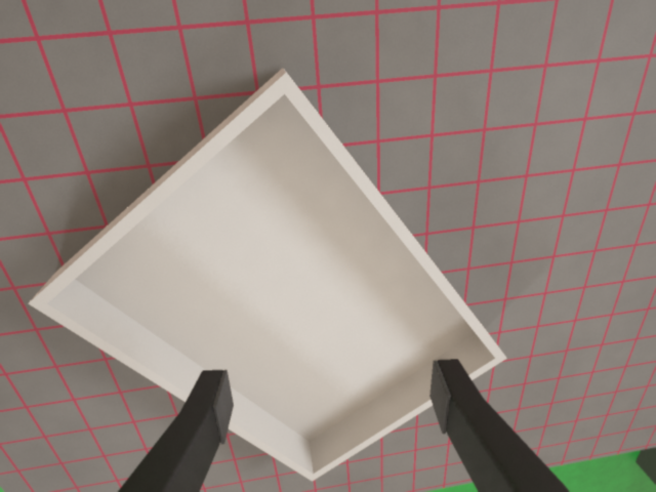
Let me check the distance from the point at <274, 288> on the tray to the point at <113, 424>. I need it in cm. 15.1
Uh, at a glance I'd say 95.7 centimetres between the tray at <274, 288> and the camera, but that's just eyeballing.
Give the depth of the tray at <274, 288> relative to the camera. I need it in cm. 23
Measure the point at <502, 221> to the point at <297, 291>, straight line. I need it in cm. 12.8
